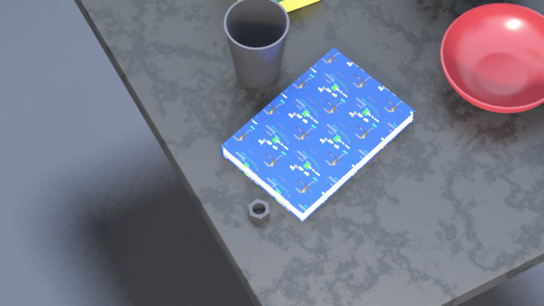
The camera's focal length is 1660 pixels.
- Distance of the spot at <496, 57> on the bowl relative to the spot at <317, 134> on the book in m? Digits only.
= 0.27
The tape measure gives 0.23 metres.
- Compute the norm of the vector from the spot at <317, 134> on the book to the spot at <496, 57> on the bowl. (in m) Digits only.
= 0.23
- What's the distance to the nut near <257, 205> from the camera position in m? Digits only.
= 1.76
